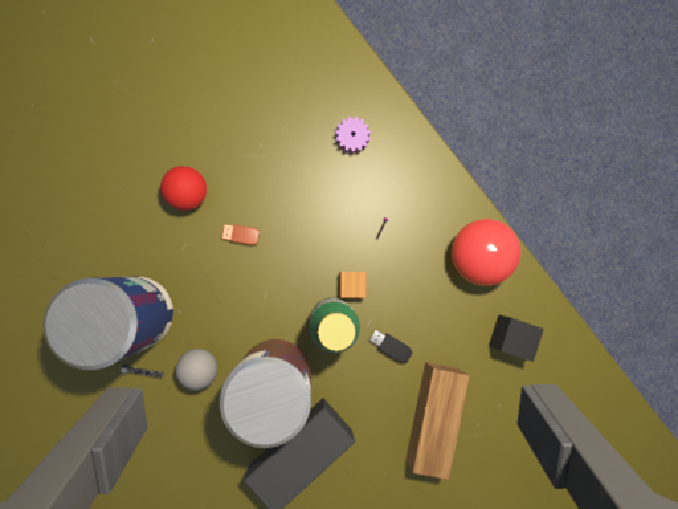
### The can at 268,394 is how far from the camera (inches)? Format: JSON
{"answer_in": 15.4}

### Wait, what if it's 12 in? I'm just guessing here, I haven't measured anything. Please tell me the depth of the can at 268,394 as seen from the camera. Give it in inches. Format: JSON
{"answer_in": 15.4}

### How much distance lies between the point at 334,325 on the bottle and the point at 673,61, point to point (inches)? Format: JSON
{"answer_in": 63.1}

